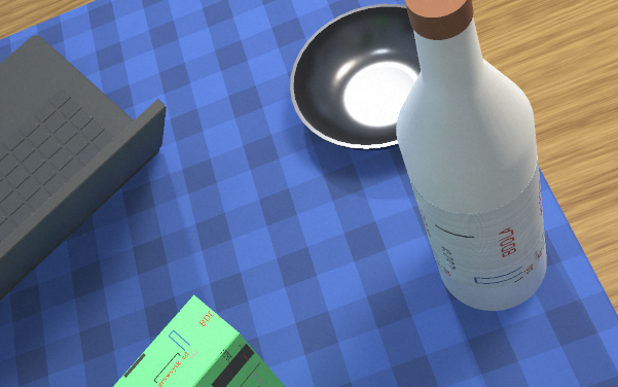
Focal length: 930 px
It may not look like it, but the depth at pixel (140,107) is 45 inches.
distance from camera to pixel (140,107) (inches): 45
